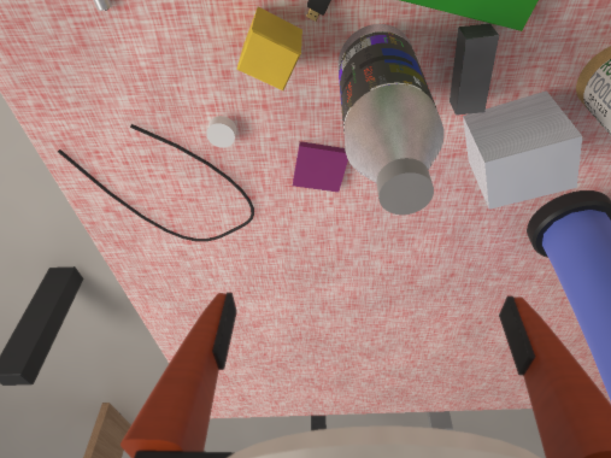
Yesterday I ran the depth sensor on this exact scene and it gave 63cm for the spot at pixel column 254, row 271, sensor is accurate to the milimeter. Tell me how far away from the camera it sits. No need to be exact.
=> 63cm
